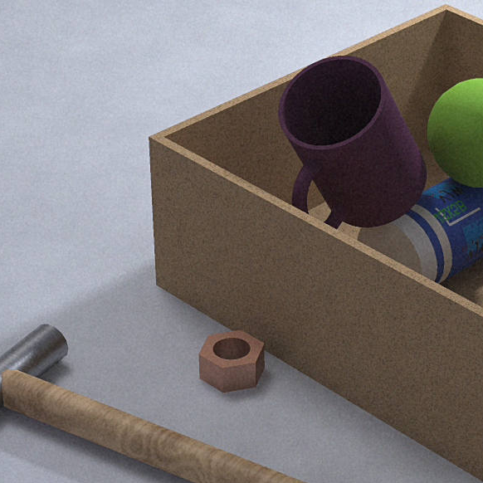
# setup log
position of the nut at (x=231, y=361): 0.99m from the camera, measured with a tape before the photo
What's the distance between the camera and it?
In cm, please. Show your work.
Distance ≈ 99.0 cm, as given
Answer: 99.0 cm
